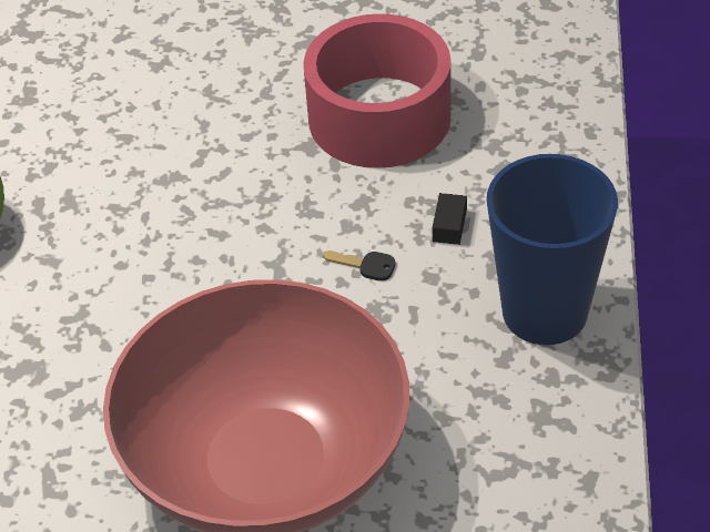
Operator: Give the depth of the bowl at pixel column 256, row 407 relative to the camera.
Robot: Around 90.9 cm
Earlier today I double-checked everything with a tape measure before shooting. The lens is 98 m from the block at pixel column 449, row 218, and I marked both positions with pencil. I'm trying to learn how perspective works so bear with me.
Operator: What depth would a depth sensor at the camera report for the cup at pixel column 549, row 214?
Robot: Around 92.8 cm
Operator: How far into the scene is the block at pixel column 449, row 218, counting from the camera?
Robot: I think there's been a mix-up: it looks like 98.4 cm, not 98 m.
